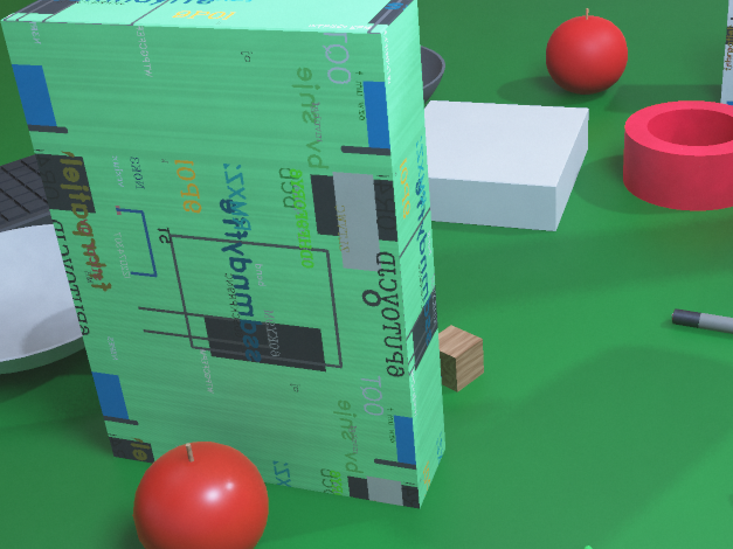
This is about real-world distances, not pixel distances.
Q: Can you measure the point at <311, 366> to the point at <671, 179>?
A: approx 411 mm
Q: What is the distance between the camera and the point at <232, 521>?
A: Approximately 543 mm.
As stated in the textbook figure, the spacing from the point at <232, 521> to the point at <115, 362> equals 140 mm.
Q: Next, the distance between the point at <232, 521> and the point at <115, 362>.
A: It comes to 140 mm.
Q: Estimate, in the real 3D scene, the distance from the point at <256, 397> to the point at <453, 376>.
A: I get 154 mm.
